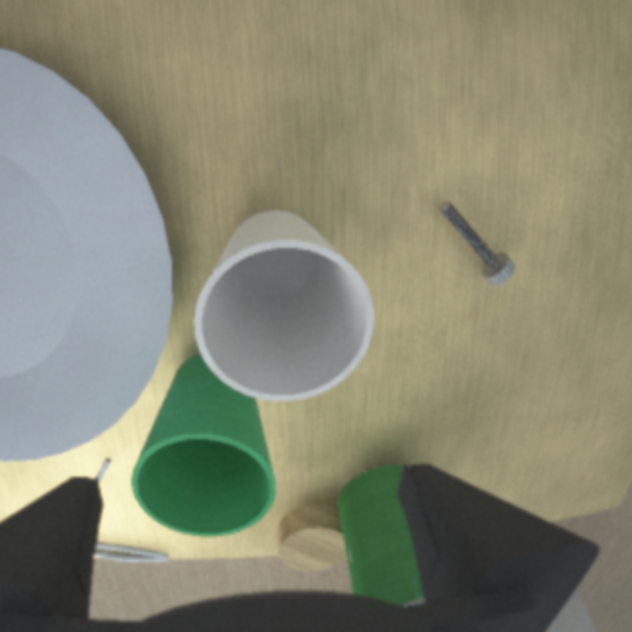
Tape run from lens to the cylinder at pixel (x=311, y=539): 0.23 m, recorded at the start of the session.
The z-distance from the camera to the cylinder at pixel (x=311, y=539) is 0.23 m.
